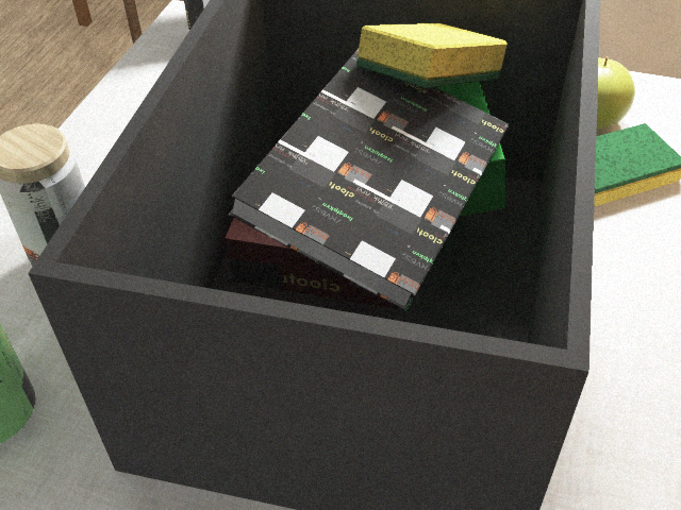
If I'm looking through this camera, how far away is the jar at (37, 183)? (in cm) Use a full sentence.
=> Measured from the camera, the jar at (37, 183) is 64.2 centimetres away.
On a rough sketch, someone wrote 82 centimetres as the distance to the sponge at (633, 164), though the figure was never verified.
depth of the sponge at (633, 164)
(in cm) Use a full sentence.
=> The camera is separated from the sponge at (633, 164) by 79.7 centimetres.
